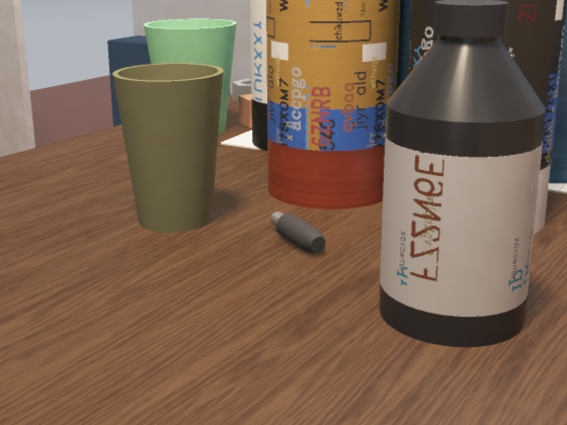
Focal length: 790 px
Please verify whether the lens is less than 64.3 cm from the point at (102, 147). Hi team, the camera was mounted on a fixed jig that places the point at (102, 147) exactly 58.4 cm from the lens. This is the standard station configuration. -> Yep
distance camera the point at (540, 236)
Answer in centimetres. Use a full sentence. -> The z-distance from the camera to the point at (540, 236) is 41.2 cm.
